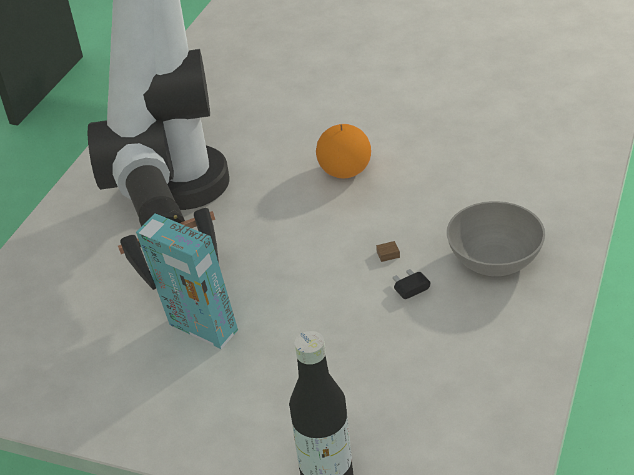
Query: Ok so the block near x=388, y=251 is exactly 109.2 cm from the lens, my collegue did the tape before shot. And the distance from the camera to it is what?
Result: 109.2 cm
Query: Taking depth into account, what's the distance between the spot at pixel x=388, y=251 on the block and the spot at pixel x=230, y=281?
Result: 16.3 cm
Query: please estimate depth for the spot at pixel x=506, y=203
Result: 109 cm
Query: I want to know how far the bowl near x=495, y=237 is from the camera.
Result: 109.9 cm
